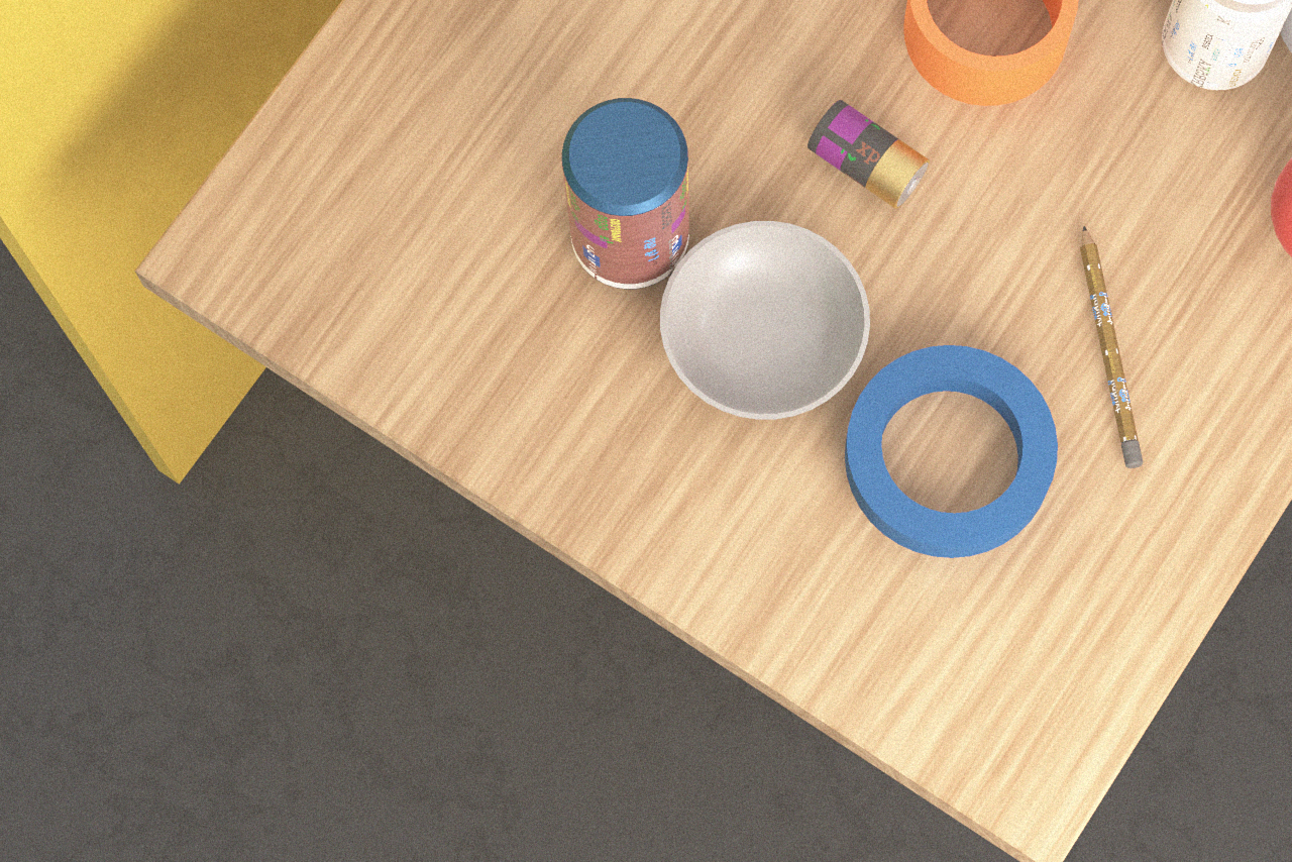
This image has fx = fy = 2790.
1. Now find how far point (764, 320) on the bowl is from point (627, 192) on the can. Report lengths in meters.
Straight line: 0.14 meters.
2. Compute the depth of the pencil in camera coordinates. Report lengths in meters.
Roughly 1.53 meters.
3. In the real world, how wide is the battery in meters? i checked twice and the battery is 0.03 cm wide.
About 0.03 meters, going by the photo. Is 0.03 cm a typo?
